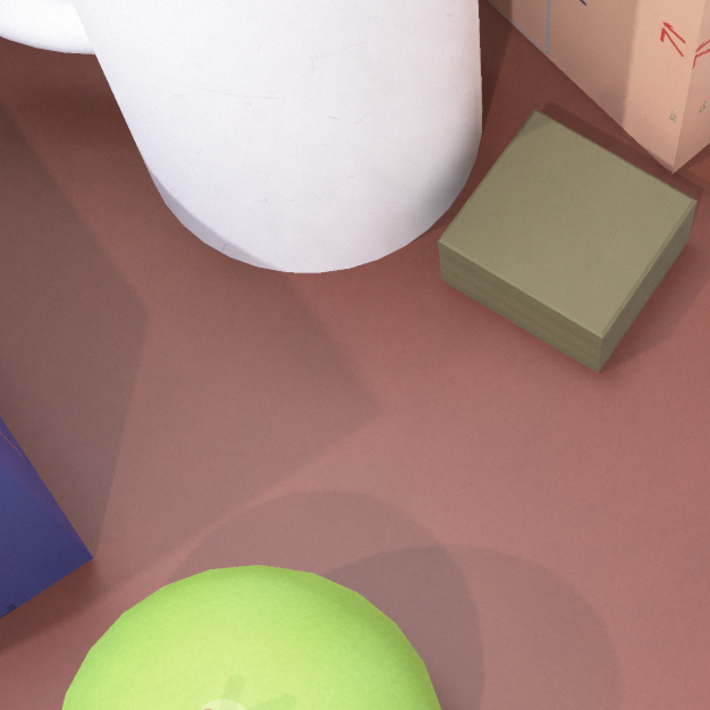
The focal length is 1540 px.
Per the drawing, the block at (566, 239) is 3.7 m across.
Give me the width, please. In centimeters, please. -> Roughly 3.7 cm. The 3.7 m figure must have the wrong number or unit.
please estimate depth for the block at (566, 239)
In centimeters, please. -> 27.7 cm.
